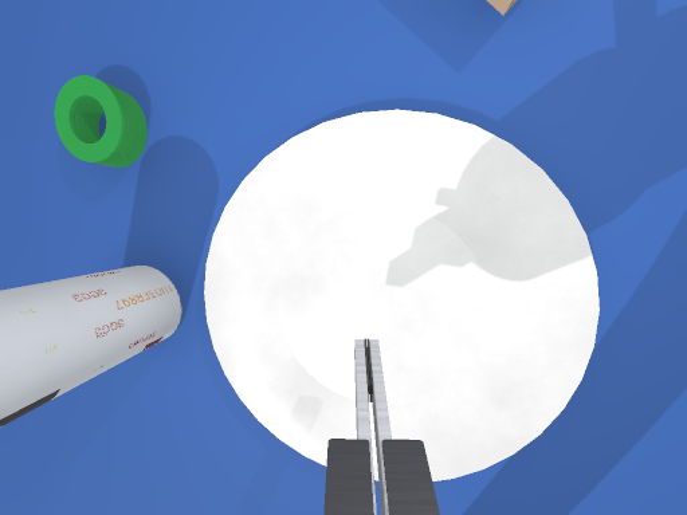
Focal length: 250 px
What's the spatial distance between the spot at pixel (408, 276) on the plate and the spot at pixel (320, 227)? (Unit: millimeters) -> 70
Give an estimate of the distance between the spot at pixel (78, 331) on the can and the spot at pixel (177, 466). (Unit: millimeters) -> 186
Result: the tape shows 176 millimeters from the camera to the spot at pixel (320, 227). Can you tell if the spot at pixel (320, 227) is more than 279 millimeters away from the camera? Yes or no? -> no
